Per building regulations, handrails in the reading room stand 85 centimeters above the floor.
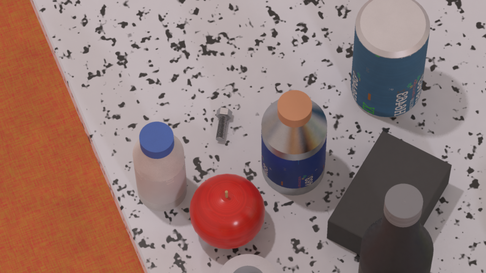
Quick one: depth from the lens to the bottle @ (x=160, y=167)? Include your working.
Actual size ≈ 4.5 cm
Edge pixels: (134, 169), (185, 163)
Size in the image = √((185 - 134)² + (169 - 163)²) = 51 px
Focal length ≈ 2010 px
Distance from the camera = focal length · actual size / size in the image = 2010 · 4.5 / 51 = 177.4 cm
